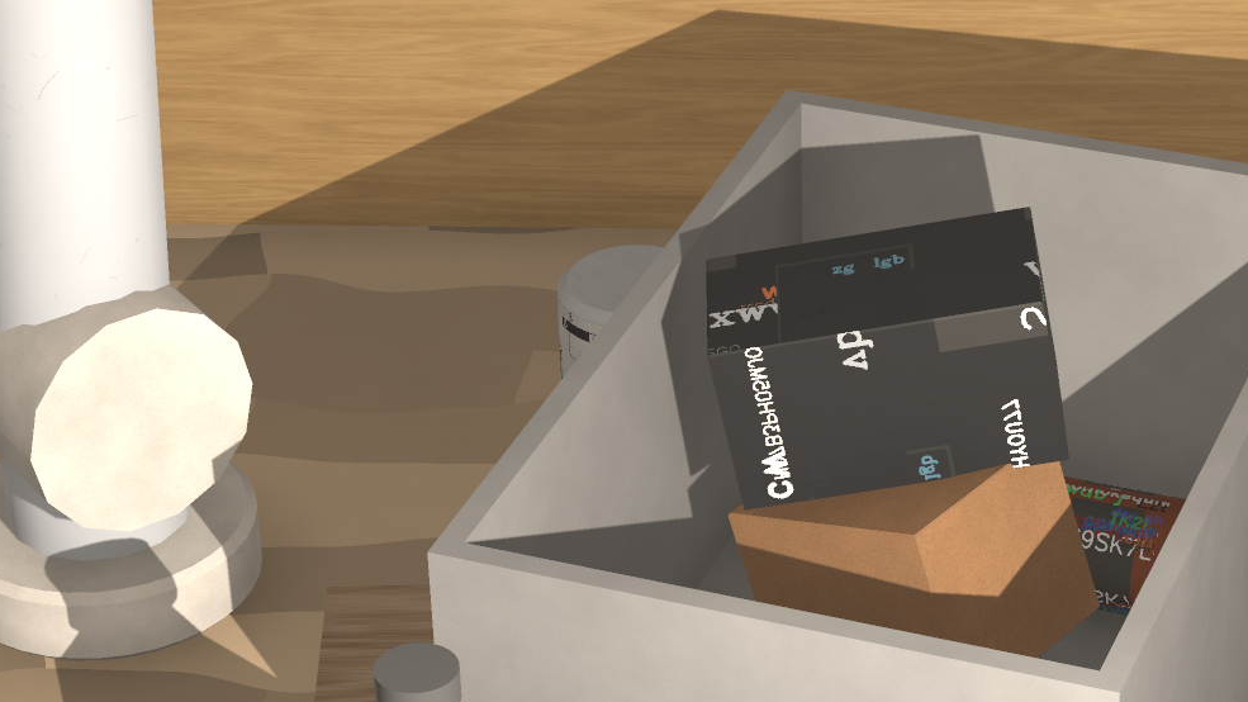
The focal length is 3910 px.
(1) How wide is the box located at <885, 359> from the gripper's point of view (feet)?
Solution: about 0.4 feet
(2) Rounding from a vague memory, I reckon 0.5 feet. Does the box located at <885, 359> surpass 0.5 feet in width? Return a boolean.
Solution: false
